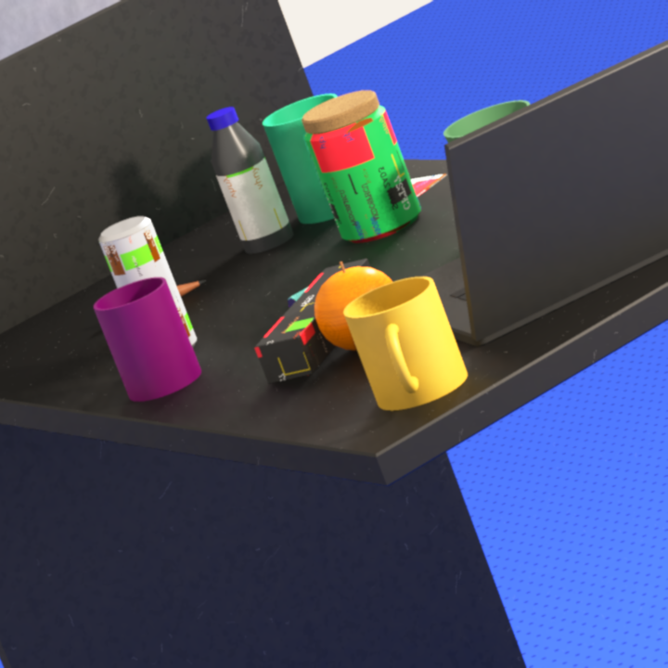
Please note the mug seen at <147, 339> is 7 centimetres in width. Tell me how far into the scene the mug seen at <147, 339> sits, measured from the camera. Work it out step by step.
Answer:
Real size ≈ 7.0 cm (given)
Edges: (112, 353), (183, 325)
Size in pixels = √((183 - 112)² + (353 - 325)²) = 76 px
Focal length ≈ 3470 px
Distance = focal length × real size / size in pixels = 3470 × 7.0 / 76 = 319.6 cm
